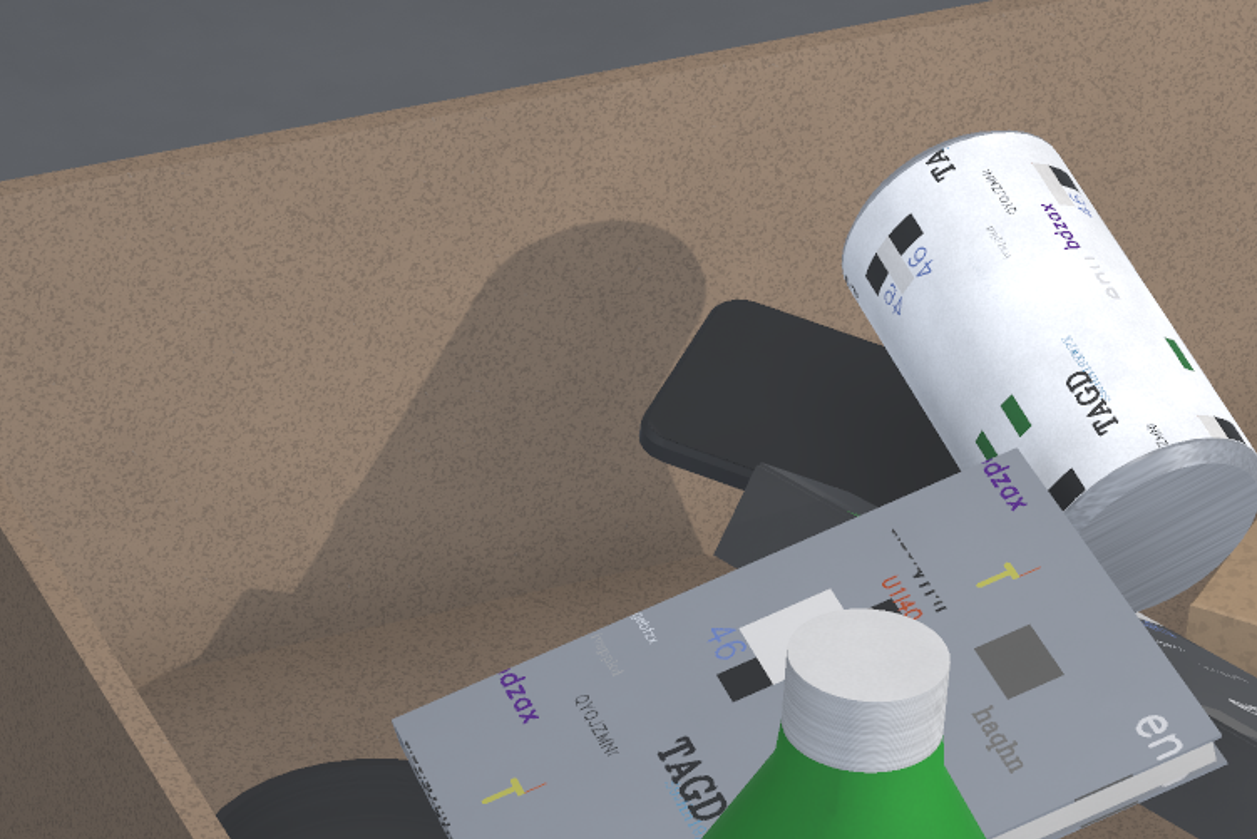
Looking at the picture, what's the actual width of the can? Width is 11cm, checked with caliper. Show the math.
Real span = 11.0 cm (as stated)
There's nothing to calculate: the width is 11.0 cm.
